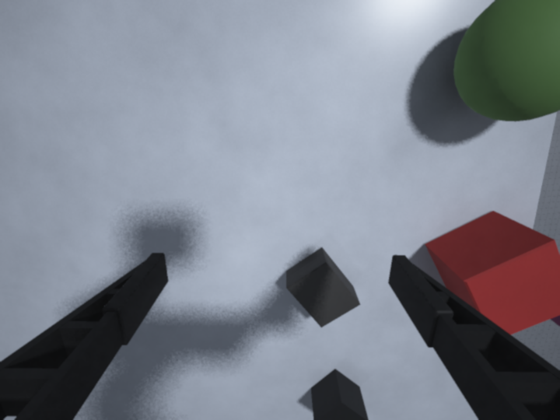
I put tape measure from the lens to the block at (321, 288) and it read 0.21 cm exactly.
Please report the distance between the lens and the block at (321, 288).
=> 0.21 cm can't be right. It looks like about 0.21 metres.
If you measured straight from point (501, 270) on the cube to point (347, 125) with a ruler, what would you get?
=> 0.13 metres.
